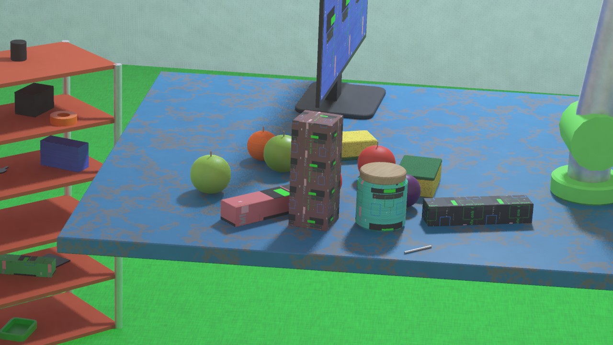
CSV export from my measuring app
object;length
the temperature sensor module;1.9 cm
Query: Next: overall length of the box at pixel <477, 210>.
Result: 20 cm
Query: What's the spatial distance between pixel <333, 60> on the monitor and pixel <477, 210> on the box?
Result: 62 cm
